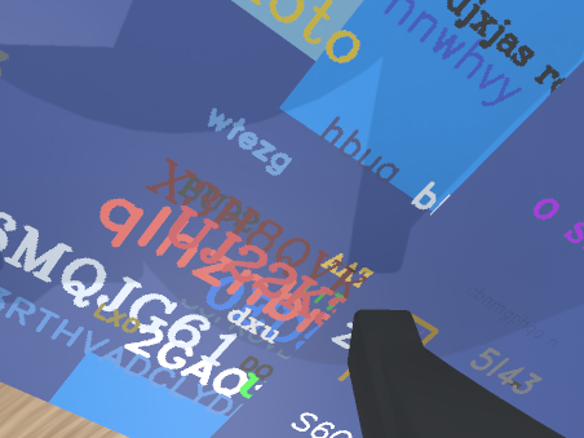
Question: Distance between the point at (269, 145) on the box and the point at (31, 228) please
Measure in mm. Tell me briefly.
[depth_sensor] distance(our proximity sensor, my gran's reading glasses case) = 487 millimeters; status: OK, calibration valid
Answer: About 44 millimeters apart.

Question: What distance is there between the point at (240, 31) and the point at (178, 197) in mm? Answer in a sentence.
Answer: I'd say 30 millimeters.

